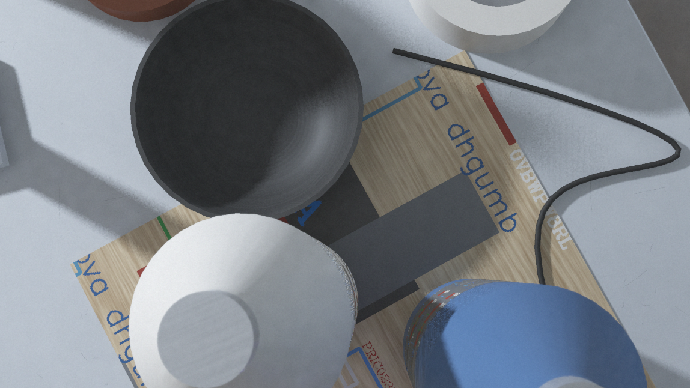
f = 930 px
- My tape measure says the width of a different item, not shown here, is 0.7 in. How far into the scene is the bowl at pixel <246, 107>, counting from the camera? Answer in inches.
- 23.9 in
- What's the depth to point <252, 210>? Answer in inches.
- 22.8 in
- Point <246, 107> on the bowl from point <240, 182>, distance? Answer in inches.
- 2 in
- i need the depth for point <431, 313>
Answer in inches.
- 18.5 in
